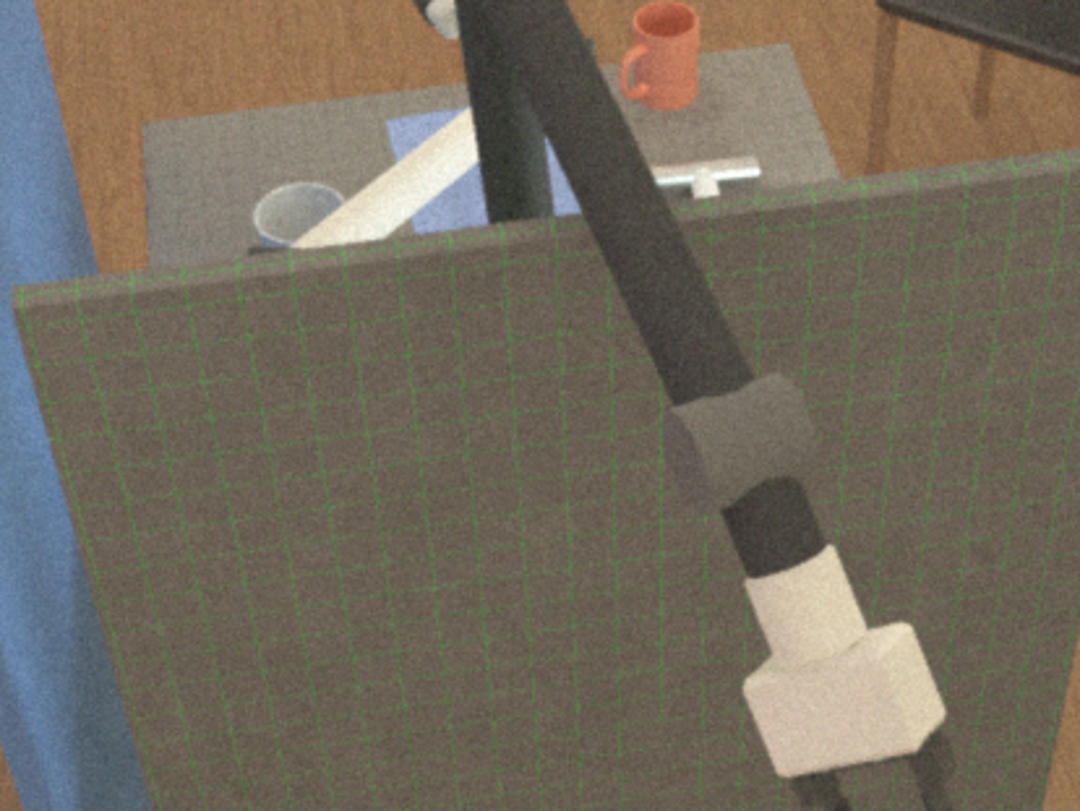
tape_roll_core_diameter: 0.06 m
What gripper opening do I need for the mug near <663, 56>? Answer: 0.07 m
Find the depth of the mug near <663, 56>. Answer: 2.27 m
